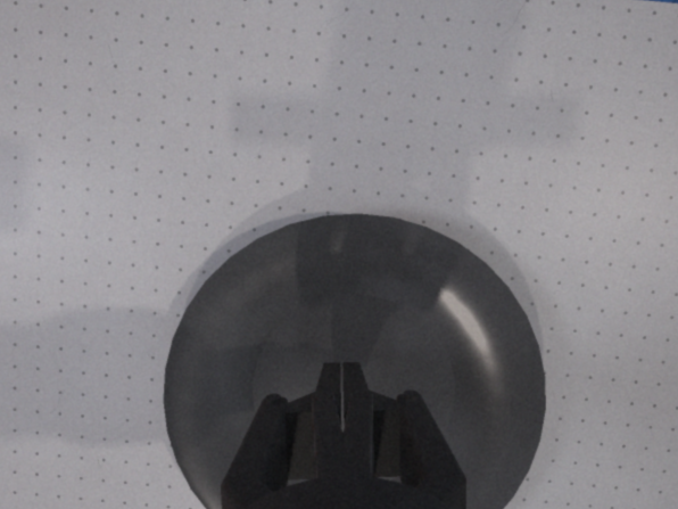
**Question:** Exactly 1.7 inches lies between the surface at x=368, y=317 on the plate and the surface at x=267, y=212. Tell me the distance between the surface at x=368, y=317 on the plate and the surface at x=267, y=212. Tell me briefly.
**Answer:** According to the information above, 1.7 inches.

